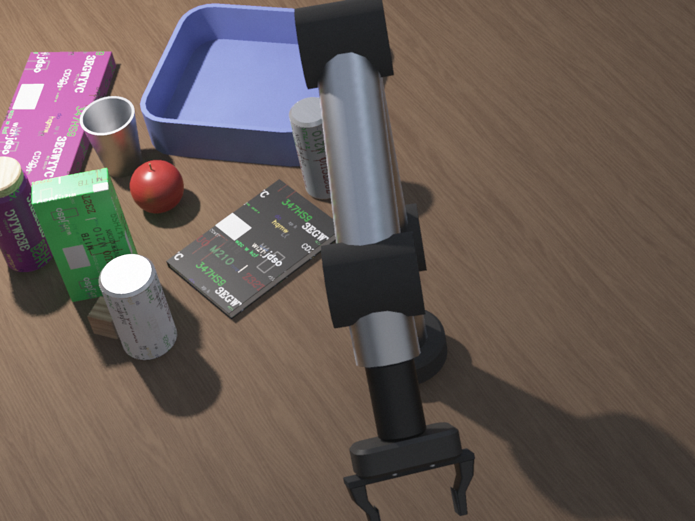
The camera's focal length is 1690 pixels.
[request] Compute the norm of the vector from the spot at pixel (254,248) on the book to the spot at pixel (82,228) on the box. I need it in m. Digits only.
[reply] 0.22
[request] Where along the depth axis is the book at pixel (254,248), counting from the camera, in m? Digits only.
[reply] 2.08
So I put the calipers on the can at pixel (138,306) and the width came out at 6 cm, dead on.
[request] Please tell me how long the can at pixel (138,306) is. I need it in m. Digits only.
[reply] 0.12
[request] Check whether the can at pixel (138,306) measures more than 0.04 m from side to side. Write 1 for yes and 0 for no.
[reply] 1
